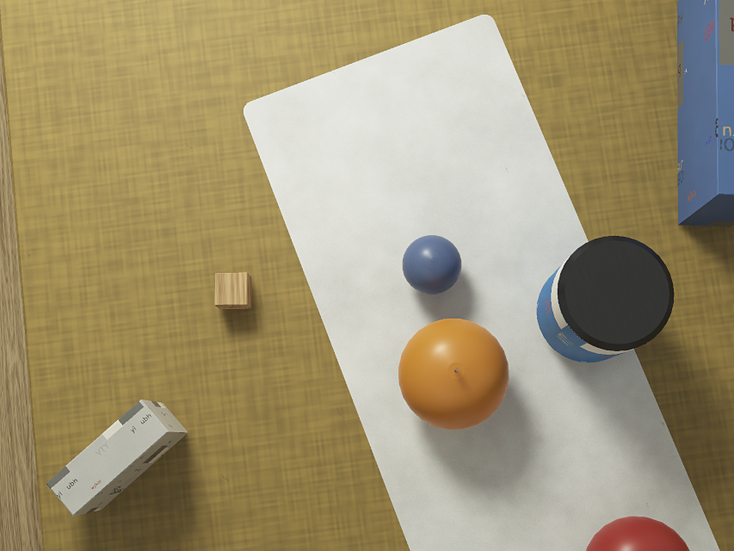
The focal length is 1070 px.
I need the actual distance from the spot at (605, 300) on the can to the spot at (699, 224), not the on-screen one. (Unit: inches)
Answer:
6.1 inches
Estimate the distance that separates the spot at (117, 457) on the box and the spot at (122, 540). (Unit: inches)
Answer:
3.6 inches
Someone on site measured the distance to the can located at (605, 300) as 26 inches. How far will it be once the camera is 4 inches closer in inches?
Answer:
22 inches
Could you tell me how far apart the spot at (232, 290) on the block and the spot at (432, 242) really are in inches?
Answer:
5.7 inches
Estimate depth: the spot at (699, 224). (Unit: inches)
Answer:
30.3 inches
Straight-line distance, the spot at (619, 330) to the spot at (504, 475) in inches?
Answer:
6.1 inches
